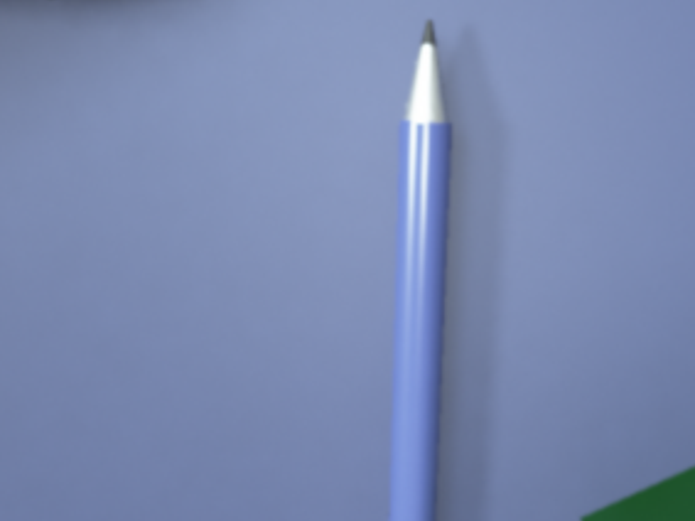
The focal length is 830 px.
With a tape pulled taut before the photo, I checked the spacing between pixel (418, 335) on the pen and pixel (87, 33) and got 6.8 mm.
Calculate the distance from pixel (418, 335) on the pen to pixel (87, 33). Roughly 6.8 cm. The 6.8 mm figure must have the wrong number or unit.
